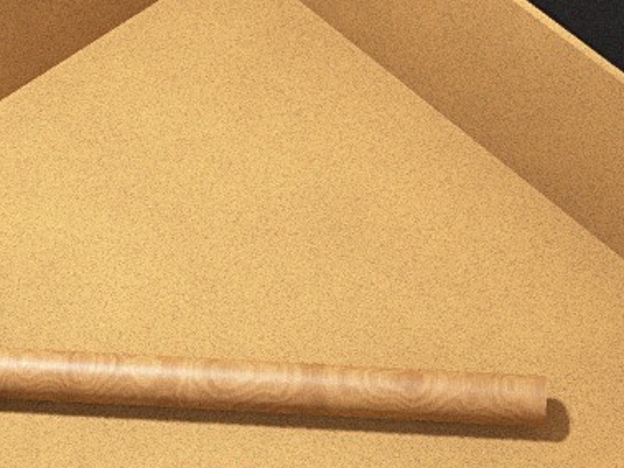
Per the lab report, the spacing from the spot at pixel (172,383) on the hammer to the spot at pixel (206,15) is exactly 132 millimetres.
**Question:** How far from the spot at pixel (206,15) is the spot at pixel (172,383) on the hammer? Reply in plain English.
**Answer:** In the real scene, the spot at pixel (172,383) on the hammer and the spot at pixel (206,15) are separated by 132 millimetres, point to point.

